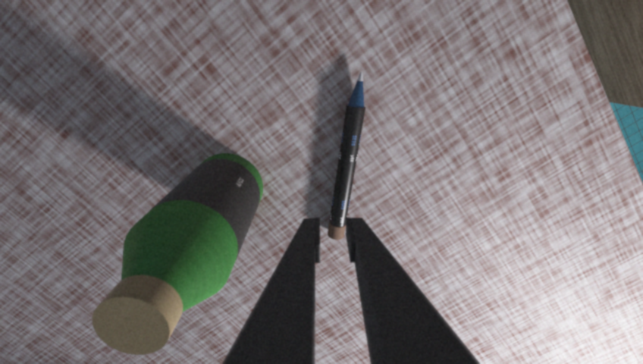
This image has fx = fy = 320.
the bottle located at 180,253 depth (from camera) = 0.147 m
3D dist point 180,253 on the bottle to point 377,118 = 0.164 m
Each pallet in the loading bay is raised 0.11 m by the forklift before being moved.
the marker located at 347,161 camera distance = 0.241 m
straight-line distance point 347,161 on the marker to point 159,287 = 0.15 m
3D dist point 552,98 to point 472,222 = 0.111 m
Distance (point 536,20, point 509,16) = 0.019 m
